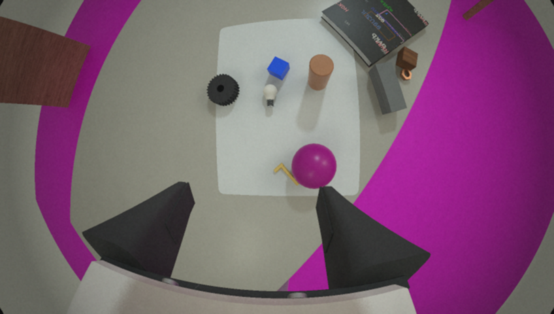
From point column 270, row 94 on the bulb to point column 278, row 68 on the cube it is 4.4 cm.
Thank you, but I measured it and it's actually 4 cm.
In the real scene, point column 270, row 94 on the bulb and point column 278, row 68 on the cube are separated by 4 cm, point to point.
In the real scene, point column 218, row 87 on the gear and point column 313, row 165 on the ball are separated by 18.3 cm, point to point.
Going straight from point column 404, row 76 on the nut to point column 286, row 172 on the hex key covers 24.3 cm.
